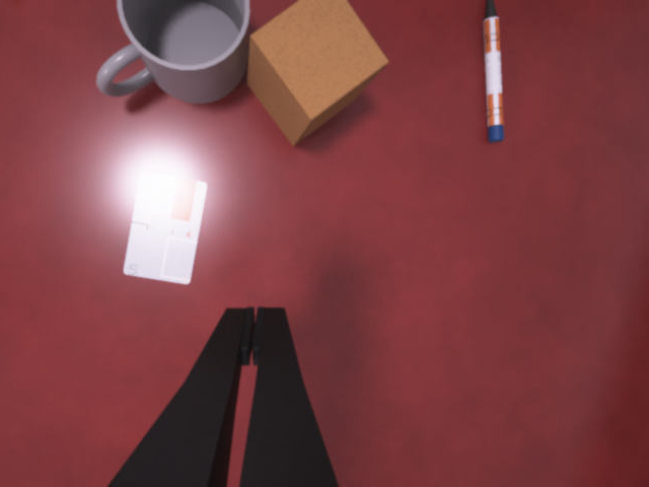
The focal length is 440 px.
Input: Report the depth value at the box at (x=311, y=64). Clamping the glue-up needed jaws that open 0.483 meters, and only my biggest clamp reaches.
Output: 0.276 meters
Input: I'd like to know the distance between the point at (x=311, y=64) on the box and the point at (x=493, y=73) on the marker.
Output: 0.196 meters
